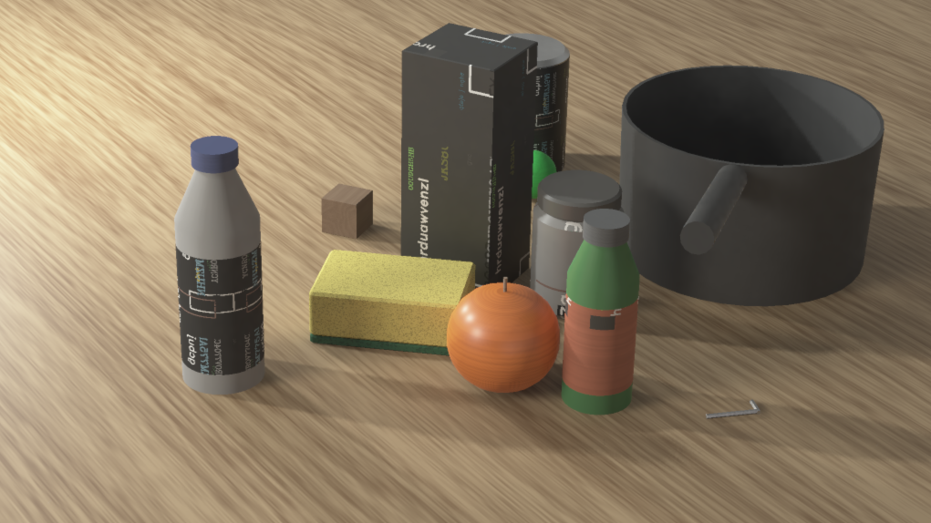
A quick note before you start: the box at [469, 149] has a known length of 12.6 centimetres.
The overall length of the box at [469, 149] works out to 12.6 centimetres.
